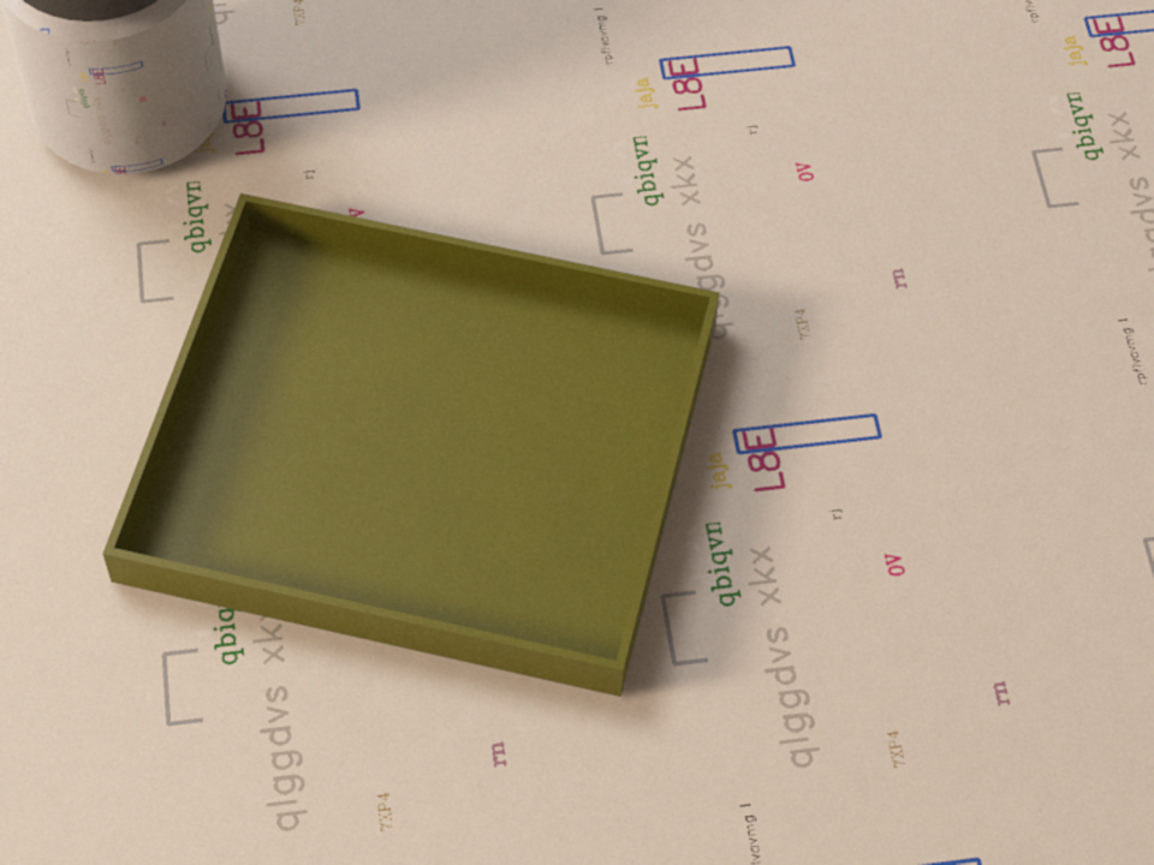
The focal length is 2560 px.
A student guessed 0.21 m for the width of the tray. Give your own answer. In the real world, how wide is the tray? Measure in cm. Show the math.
Distance ≈ 87.7 cm
Edge pixels: (168, 381), (671, 495)
Apparent size = √((671 - 168)² + (495 - 381)²) = 516 px
Physical size = distance × apparent size / focal length = 87.7 × 516 / 2560 = 17.7 cm
